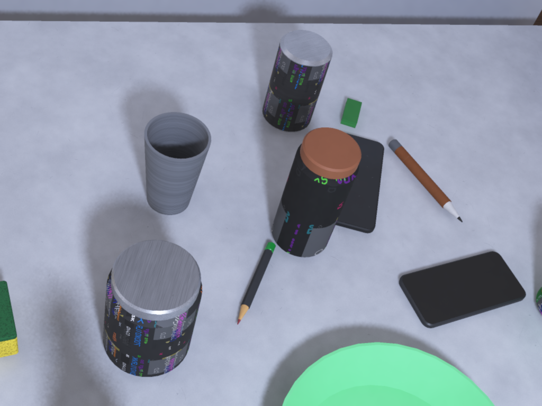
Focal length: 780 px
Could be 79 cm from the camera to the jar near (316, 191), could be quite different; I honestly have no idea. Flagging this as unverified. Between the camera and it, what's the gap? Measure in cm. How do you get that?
Physical size ≈ 6.5 cm
Opposite edges: (286, 182), (345, 202)
Apparent size = sqrt((345 - 286)^2 + (202 - 182)^2) = 62 px
Distance from the camera = focal length * physical size / apparent size = 780 * 6.5 / 62 = 81.8 cm
